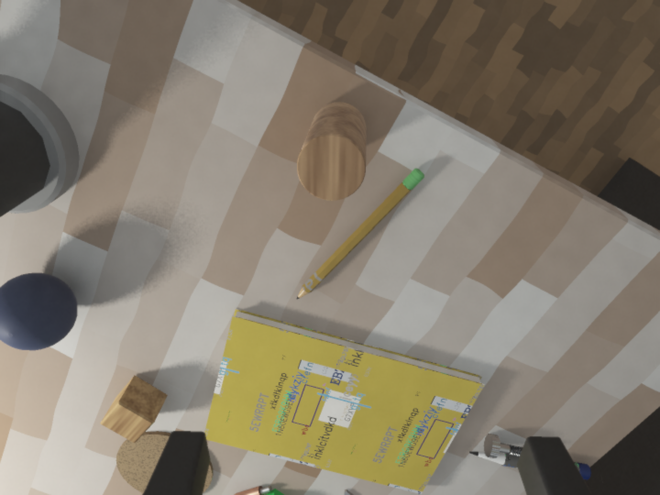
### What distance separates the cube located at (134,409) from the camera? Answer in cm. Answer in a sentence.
The cube located at (134,409) has a depth from the camera of 40.9 cm.

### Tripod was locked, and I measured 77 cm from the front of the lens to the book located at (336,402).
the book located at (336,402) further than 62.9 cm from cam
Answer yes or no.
yes

